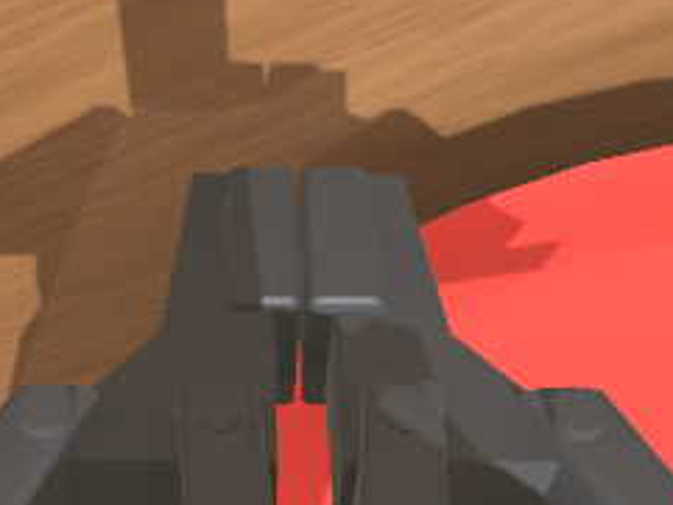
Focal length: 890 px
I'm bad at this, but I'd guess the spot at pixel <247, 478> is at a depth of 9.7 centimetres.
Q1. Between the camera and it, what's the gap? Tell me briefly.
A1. Depth: 7.3 centimetres.

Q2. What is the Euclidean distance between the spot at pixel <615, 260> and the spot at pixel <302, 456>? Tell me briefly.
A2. ~8.3 centimetres

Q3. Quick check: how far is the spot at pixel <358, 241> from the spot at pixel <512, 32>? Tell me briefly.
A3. Around 6.1 centimetres, point to point.

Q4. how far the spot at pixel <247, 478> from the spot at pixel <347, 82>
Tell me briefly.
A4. approx 8.5 centimetres

